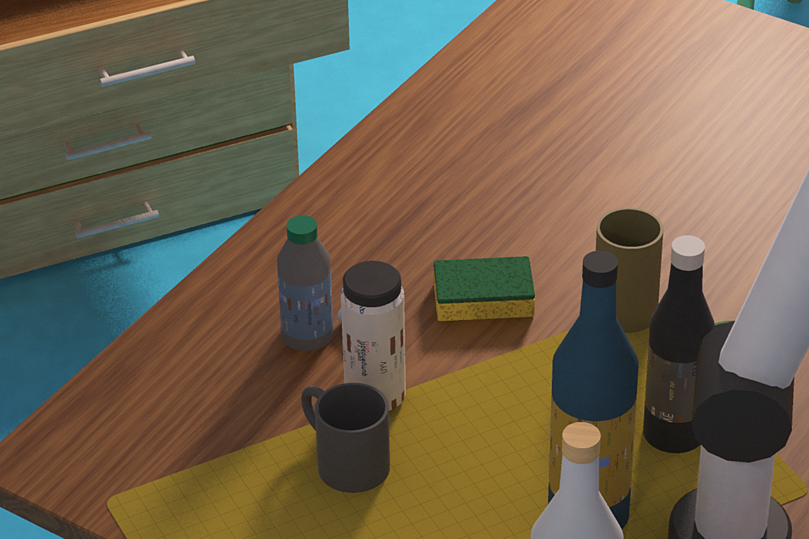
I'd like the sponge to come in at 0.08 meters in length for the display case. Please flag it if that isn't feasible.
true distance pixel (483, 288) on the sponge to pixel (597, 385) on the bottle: 0.37 meters
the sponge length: 0.1 meters
